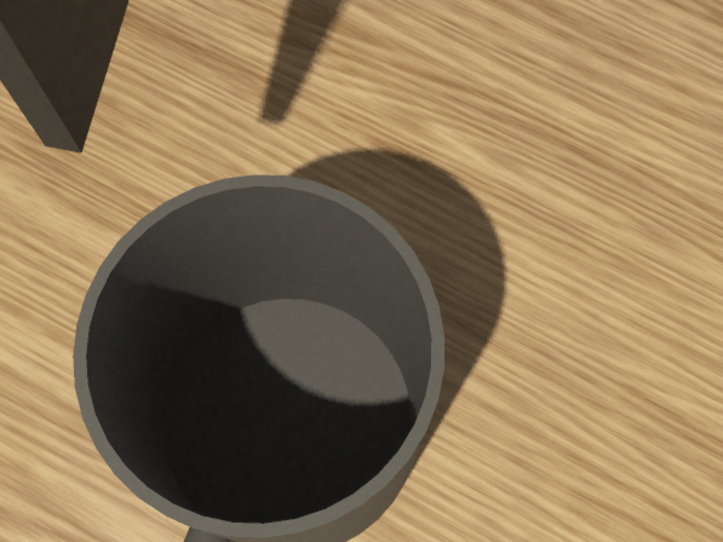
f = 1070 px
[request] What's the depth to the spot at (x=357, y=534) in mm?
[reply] I'd estimate 328 mm.
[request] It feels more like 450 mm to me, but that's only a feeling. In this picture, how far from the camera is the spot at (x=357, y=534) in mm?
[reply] Estimated at 328 mm.
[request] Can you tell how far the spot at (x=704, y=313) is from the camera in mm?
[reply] Approximately 356 mm.
